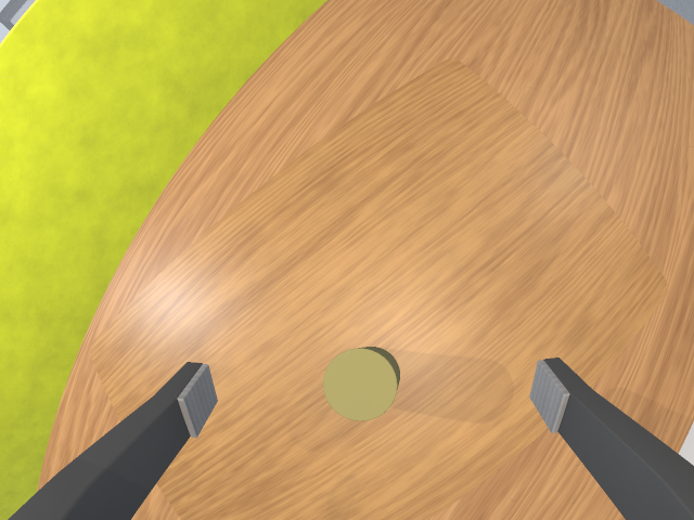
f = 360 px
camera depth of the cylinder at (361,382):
7 in.
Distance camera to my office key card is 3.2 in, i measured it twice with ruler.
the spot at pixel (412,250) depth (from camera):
9.7 in.
